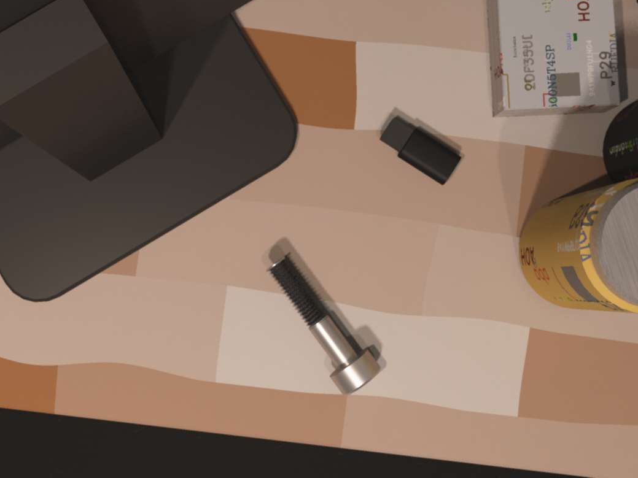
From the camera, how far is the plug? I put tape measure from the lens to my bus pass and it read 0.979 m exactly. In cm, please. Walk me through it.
Real size ≈ 5.2 cm
Edge pixels: (385, 128), (452, 171)
Size in pixels = √((452 − 385)² + (171 − 128)²) = 80 px
Focal length ≈ 1020 px
Depth = focal length × real size / size in pixels = 1020 × 5.2 / 80 = 66.3 cm
